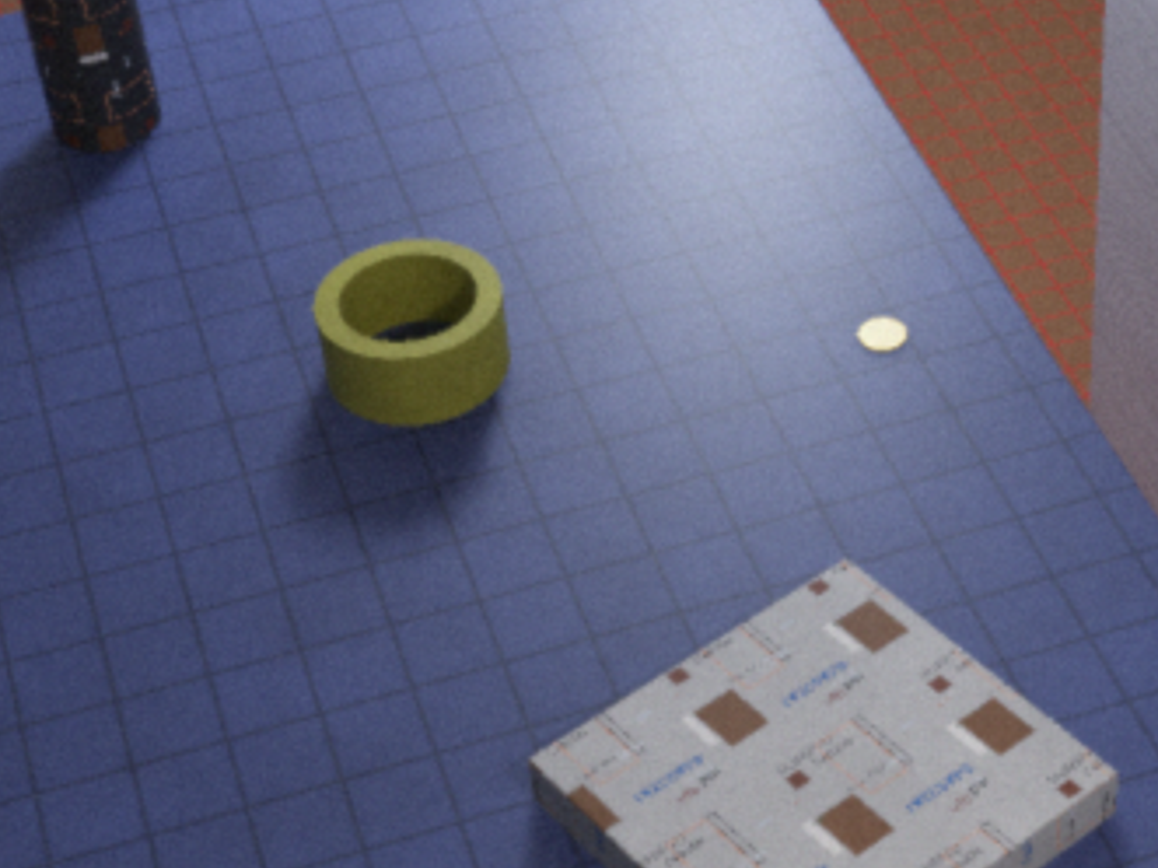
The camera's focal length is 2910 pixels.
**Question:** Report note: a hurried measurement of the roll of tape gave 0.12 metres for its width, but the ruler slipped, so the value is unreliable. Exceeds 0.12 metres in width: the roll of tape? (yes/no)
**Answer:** No

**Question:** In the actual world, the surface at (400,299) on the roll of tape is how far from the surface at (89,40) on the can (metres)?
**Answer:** Estimated: 0.26 metres.

